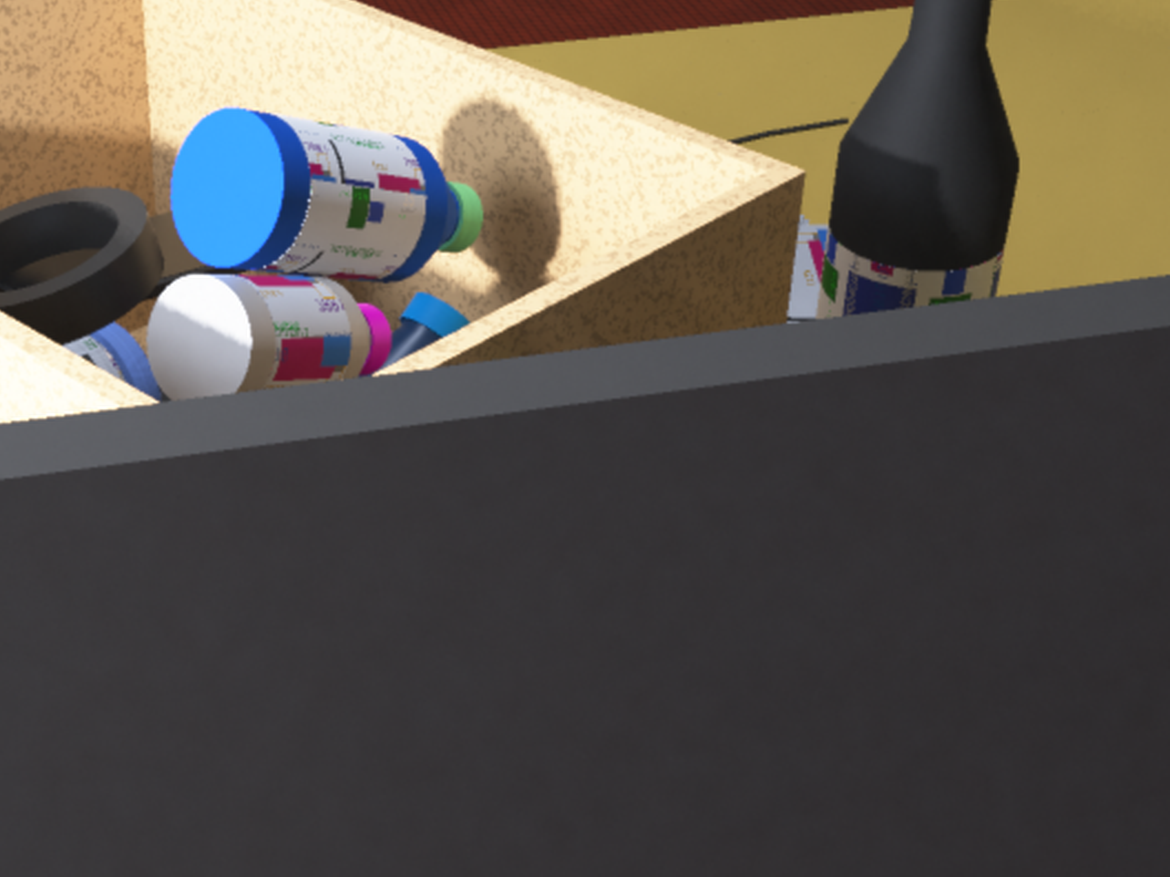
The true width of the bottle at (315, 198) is 2.3 inches.
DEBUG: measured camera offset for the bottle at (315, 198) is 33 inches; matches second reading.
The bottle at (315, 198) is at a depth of 33 inches.
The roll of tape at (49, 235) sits 38.7 inches from the camera.
